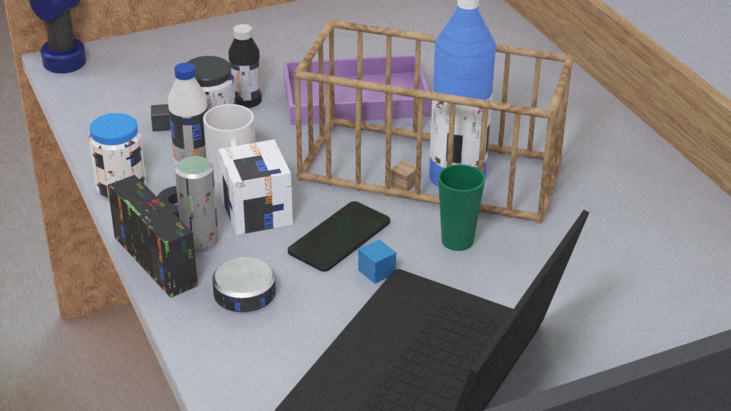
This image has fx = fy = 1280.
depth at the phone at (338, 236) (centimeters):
184.2
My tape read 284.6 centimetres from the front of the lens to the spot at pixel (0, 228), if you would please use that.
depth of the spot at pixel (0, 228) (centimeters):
284.6
